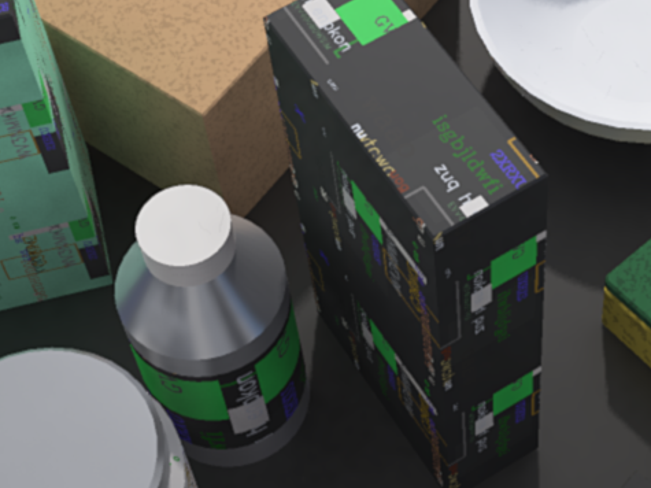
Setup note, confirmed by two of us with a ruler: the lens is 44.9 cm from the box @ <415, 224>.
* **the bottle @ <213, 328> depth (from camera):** 52.6 cm.
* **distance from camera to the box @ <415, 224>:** 44.9 cm.
